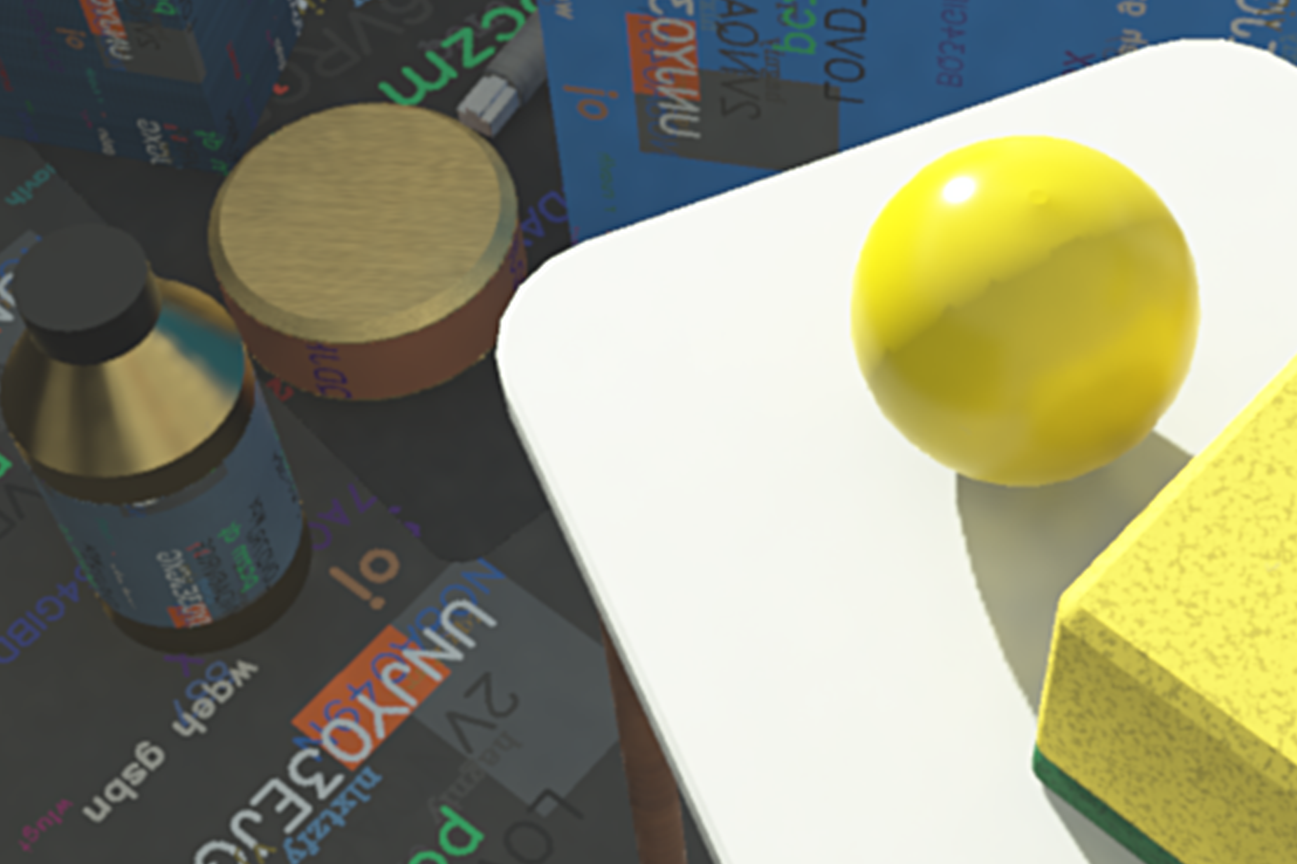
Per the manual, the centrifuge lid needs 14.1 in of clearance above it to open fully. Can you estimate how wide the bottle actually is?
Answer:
The bottle: about 2.2 in.
